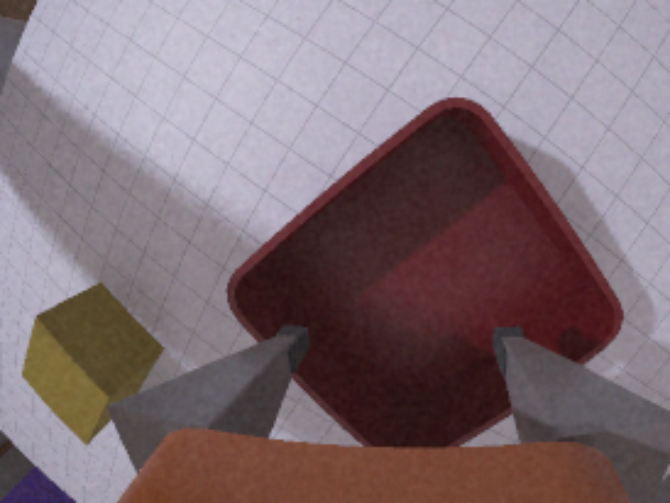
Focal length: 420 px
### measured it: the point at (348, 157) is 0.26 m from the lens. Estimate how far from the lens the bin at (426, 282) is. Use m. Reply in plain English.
The depth is 0.266 m.

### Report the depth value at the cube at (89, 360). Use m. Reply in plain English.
Depth: 0.265 m.

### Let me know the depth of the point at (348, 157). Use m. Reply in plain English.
0.26 m.

